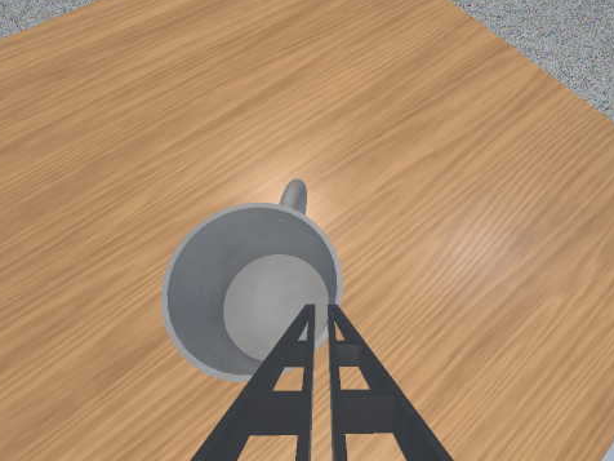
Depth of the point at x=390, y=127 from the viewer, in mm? 301 mm.
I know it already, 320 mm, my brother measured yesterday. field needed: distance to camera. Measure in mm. 320 mm.
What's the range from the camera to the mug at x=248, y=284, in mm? 260 mm.
